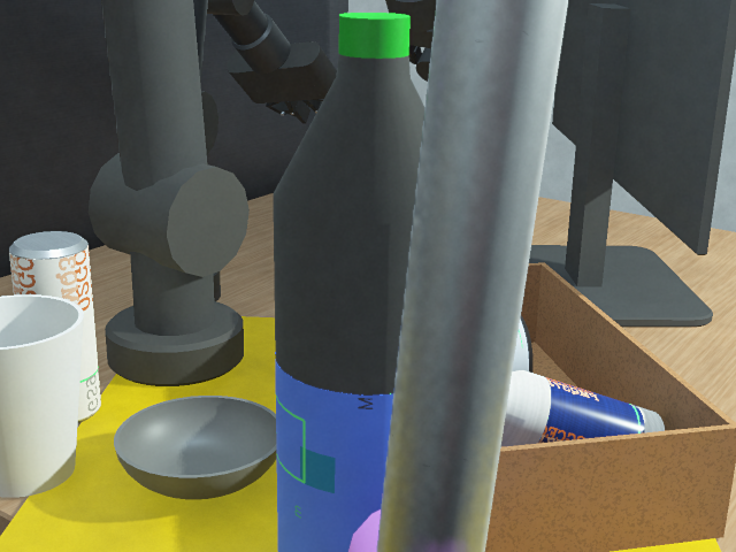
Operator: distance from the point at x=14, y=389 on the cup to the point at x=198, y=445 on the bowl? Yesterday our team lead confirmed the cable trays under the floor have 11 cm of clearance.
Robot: 13.9 cm
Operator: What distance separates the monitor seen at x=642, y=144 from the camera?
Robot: 87.6 cm
